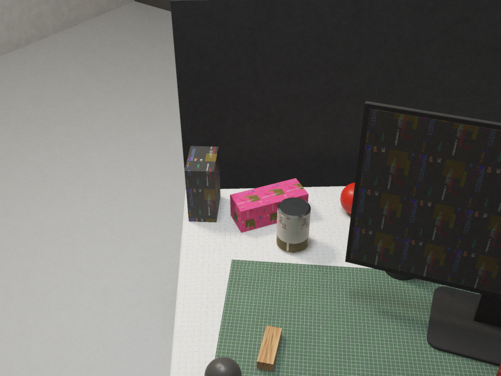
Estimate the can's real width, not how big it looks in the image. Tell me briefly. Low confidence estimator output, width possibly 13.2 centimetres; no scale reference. Approximately 7.2 centimetres.
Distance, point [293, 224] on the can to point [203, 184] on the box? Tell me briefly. Roughly 23.4 centimetres.
